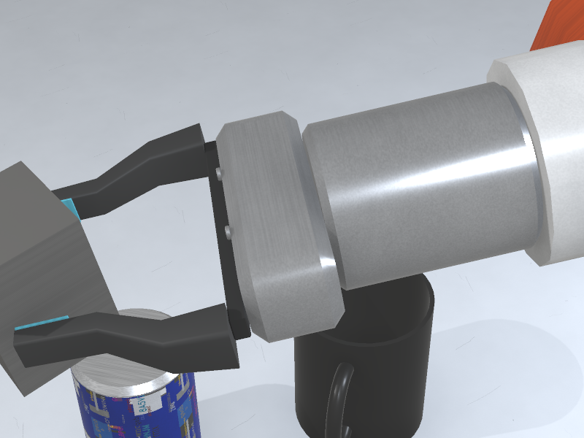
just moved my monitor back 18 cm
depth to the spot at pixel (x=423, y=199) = 33.9 cm
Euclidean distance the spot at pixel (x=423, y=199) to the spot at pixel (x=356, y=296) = 36.4 cm
